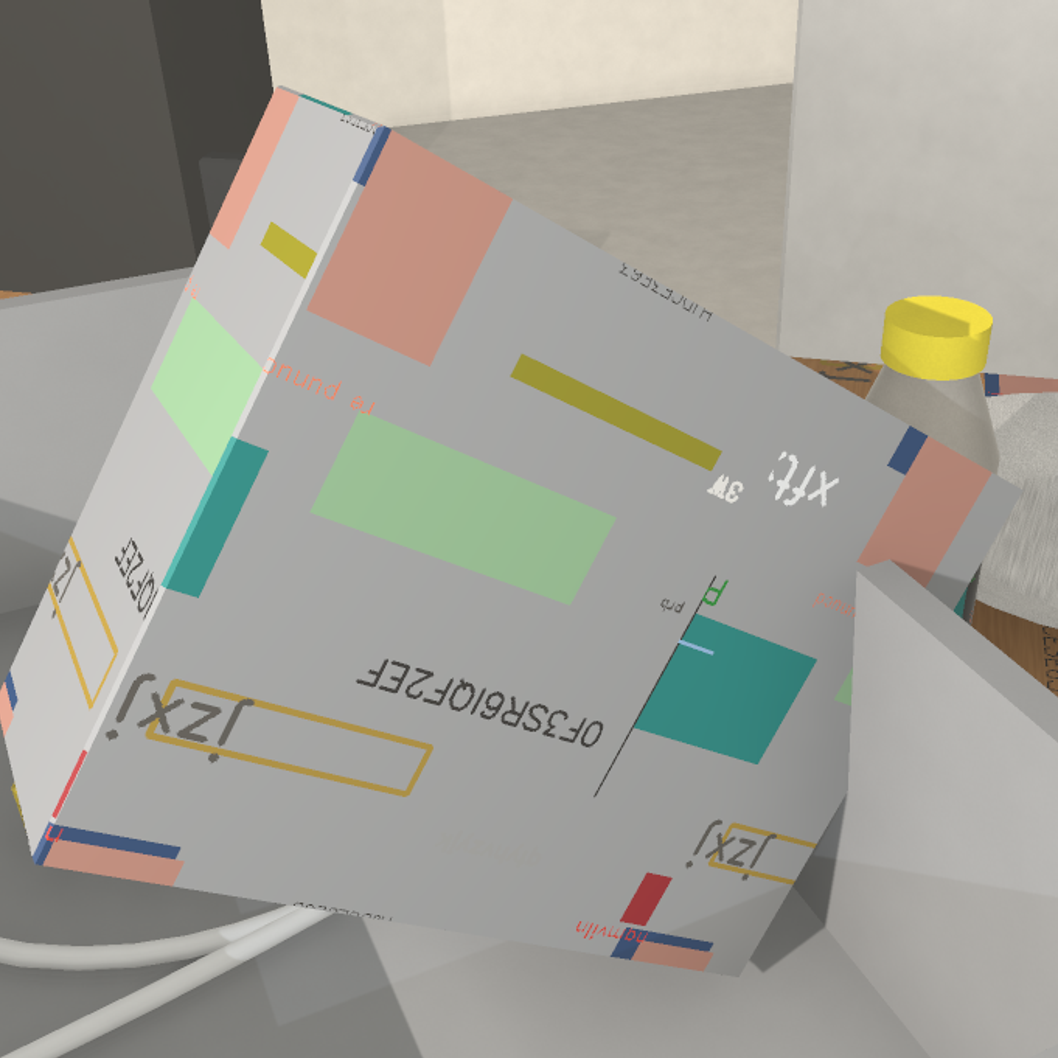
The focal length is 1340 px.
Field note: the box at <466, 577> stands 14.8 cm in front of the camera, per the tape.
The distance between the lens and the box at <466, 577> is 14.8 cm.
